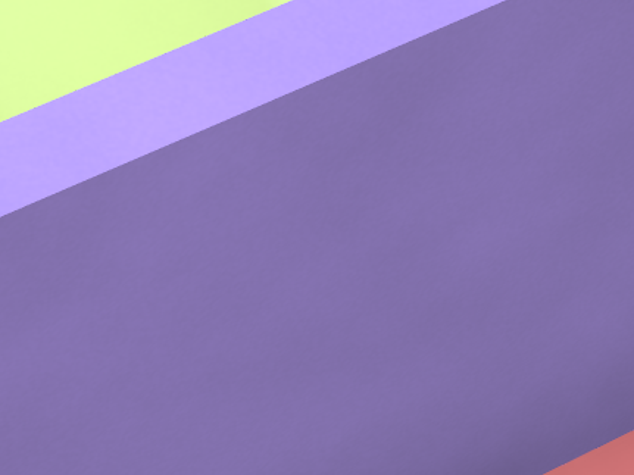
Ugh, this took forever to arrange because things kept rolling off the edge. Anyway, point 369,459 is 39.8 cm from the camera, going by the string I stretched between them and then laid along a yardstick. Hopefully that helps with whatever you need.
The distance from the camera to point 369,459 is 39.8 cm.
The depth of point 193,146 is 32.9 cm.
